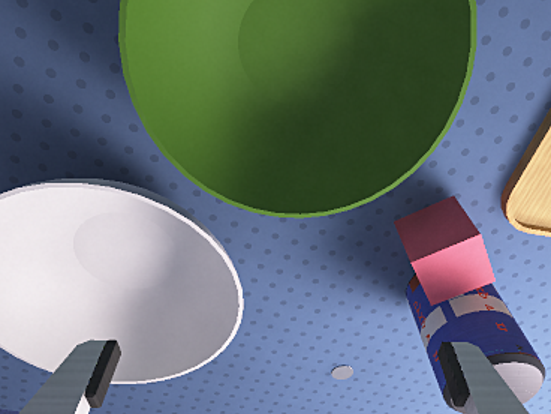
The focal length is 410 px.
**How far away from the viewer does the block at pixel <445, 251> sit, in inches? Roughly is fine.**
about 11 inches

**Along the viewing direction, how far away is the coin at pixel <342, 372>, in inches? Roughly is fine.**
about 17 inches

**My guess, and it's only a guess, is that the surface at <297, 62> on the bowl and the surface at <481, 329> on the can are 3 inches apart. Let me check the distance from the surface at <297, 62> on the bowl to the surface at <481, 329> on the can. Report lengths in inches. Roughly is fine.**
about 9 inches

